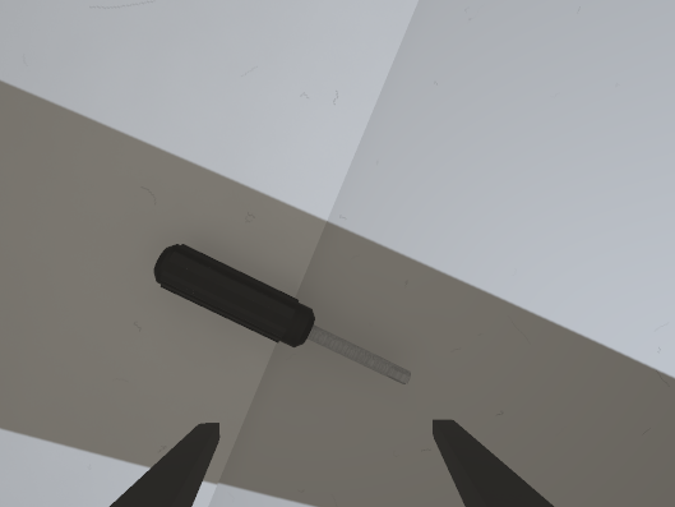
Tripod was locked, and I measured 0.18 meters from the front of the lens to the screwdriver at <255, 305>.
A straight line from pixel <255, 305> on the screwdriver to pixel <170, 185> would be 0.07 meters long.
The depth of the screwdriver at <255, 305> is 0.18 meters.
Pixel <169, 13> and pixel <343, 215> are 0.11 meters apart.
